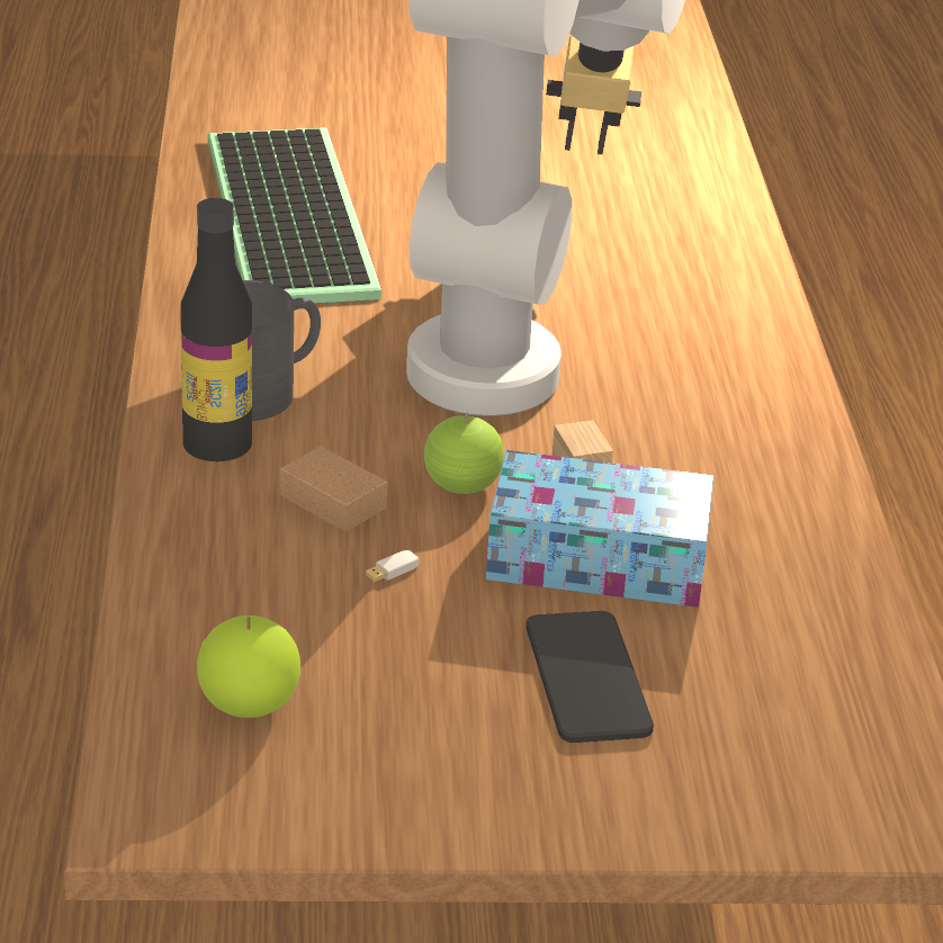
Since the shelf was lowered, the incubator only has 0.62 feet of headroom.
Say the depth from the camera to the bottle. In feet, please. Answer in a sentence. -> Measured from the camera, the bottle is 6.4 feet away.
